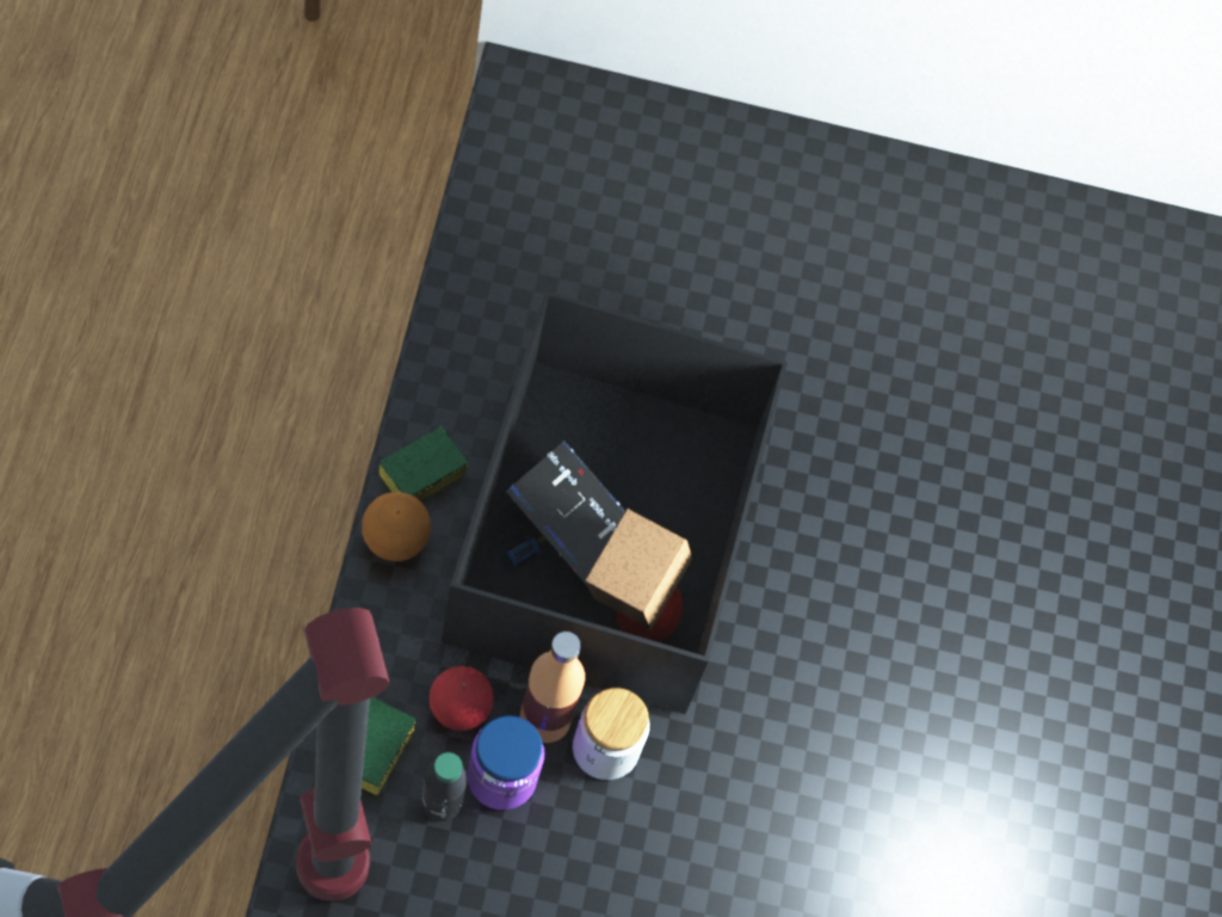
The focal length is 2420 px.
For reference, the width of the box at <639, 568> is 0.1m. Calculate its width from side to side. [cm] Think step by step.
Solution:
True size = 10.0 cm (from the question)
There's nothing to calculate: the width is 10.0 cm.
